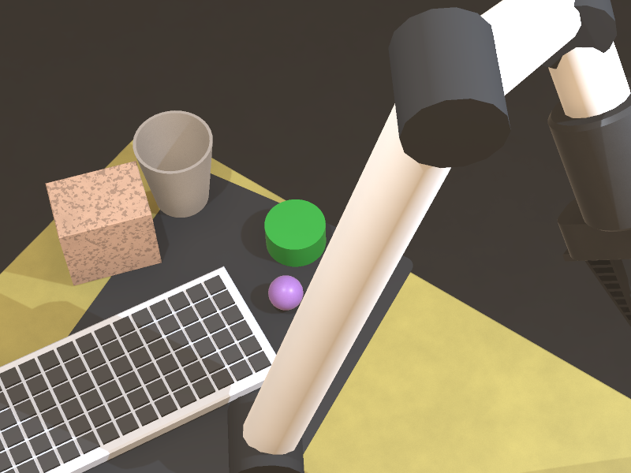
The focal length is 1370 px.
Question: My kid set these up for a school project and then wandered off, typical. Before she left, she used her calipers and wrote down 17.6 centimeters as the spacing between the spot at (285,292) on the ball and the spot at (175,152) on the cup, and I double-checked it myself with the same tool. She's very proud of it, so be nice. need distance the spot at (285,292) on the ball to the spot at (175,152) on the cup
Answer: 17.6 centimeters.

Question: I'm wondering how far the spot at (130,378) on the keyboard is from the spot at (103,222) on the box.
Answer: About 12.9 centimeters.

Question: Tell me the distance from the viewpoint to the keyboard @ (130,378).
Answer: About 111.3 centimeters.

